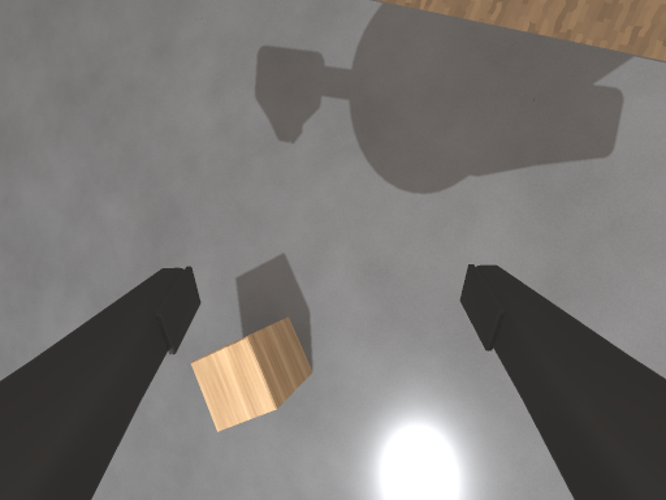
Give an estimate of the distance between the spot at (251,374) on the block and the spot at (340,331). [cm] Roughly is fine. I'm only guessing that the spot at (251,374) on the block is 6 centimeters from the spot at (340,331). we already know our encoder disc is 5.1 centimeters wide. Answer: 5 centimeters
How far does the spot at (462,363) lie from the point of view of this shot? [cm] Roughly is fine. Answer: 16 centimeters
